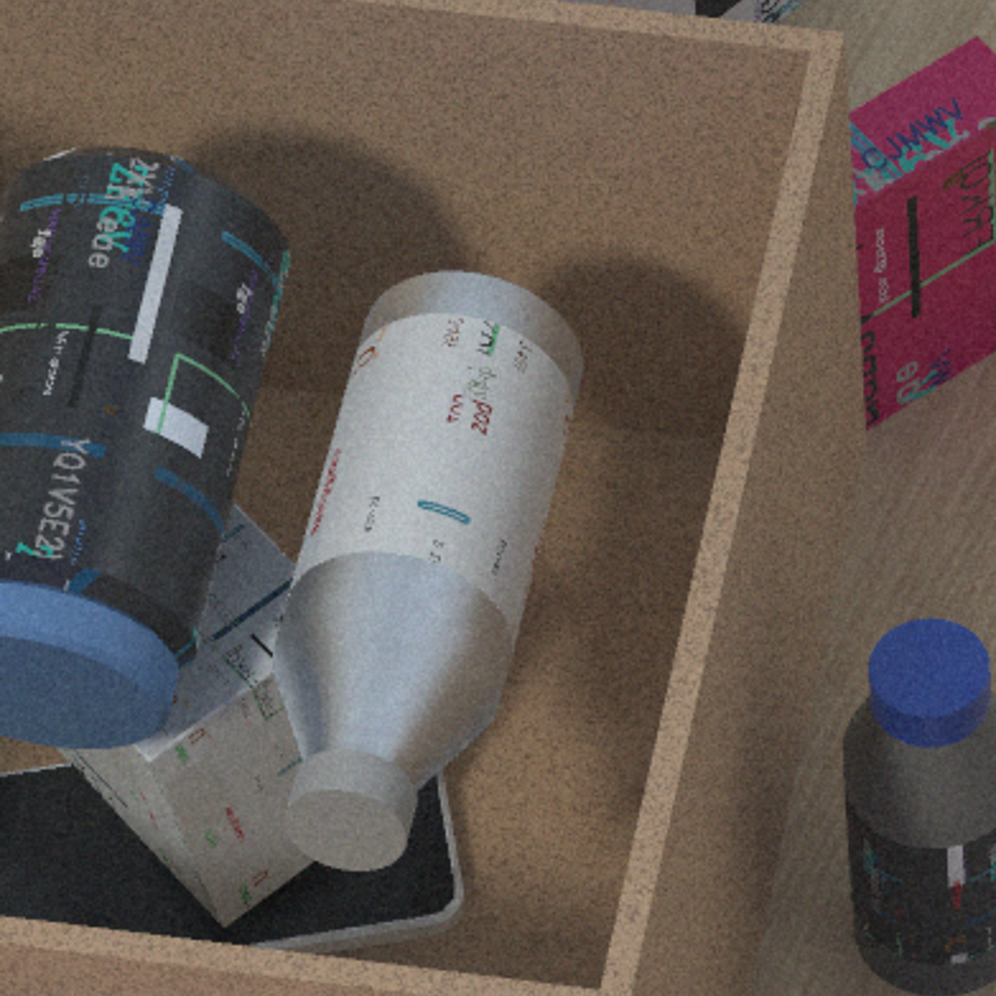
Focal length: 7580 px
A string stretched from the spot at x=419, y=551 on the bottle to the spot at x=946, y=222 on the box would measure 0.2 metres.
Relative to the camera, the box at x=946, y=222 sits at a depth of 2 metres.
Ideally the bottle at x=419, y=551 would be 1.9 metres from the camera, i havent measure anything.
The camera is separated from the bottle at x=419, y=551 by 1.8 metres.
